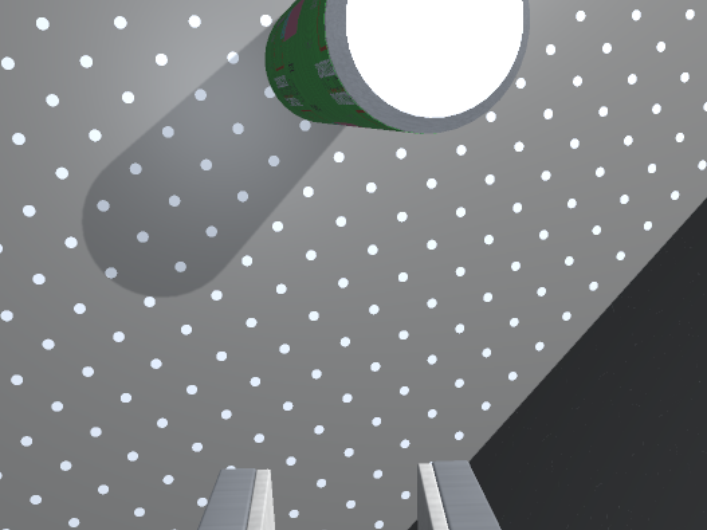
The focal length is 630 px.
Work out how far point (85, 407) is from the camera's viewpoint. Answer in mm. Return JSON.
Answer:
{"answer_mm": 285}
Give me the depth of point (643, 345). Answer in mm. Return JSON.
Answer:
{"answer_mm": 730}
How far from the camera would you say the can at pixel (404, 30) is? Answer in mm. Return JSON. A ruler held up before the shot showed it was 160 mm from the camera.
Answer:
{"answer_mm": 160}
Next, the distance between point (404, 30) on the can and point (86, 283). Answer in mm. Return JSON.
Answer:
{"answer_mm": 208}
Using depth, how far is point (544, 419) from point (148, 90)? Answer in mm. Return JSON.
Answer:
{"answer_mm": 709}
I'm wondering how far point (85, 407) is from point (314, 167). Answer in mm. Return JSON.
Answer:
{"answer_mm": 166}
